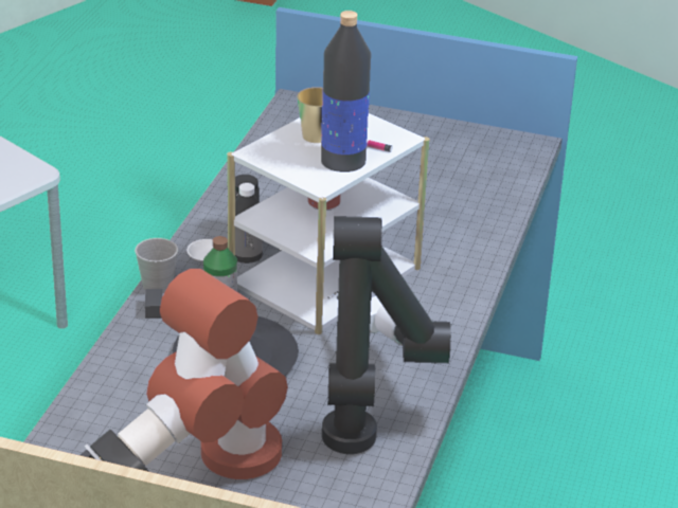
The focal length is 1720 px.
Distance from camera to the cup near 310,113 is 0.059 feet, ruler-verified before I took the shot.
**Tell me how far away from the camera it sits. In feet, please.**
That 0.059 feet doesn't fit this picture. I'd estimate 10.9 feet.

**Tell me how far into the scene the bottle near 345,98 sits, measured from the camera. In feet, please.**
approximately 10.5 feet

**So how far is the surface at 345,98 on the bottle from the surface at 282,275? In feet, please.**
approximately 1.6 feet

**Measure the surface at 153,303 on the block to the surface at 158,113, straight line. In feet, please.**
approximately 6.9 feet

